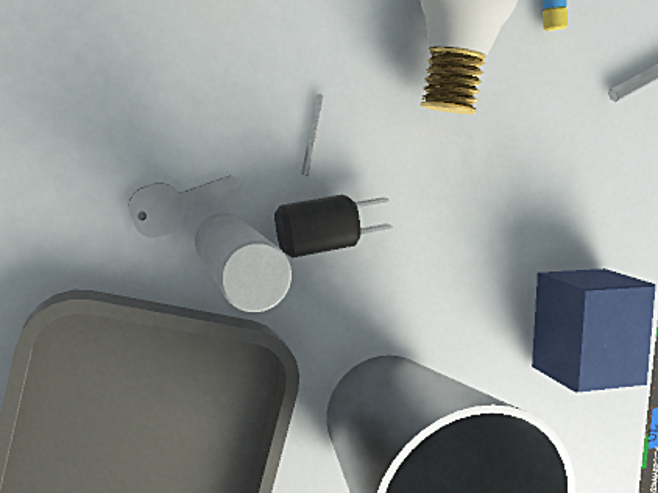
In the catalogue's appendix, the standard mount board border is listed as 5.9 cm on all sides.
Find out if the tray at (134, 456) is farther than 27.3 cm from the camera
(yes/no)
Yes.
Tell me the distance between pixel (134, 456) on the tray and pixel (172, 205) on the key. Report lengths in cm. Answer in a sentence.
The Euclidean distance from pixel (134, 456) on the tray to pixel (172, 205) on the key measures 11.8 cm.
